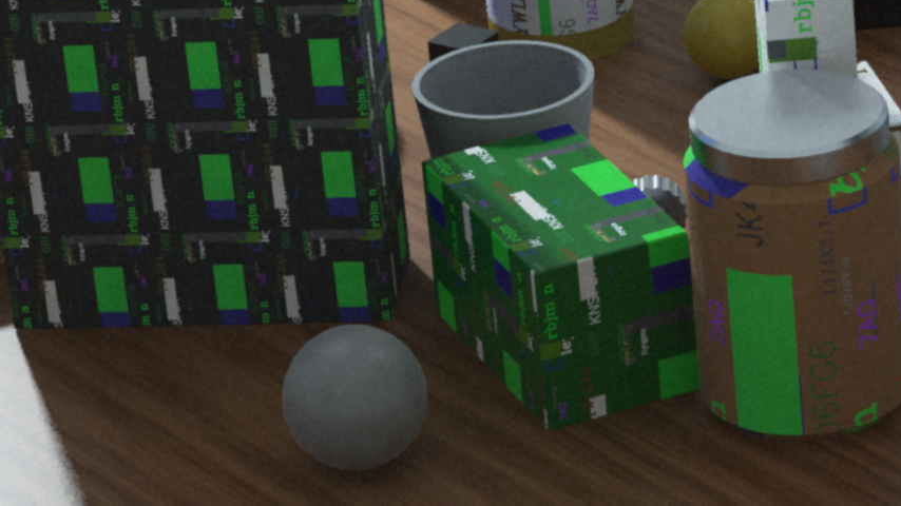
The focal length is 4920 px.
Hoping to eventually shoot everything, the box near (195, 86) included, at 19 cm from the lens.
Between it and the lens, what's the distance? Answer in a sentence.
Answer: I'd estimate 201 cm.
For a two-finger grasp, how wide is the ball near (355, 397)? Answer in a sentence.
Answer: That'd be about 6 cm.
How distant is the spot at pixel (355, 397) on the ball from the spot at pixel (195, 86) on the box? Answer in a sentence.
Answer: That's roughly 18 cm.
